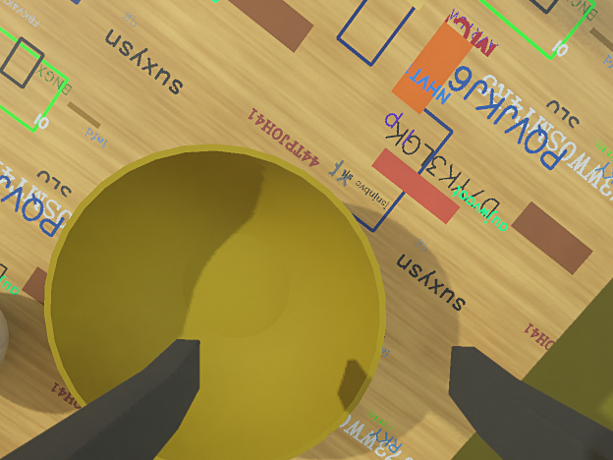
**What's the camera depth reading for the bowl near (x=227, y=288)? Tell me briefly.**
Close to 23.4 centimeters.

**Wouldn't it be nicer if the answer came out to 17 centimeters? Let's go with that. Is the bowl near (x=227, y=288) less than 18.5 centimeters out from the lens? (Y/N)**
N

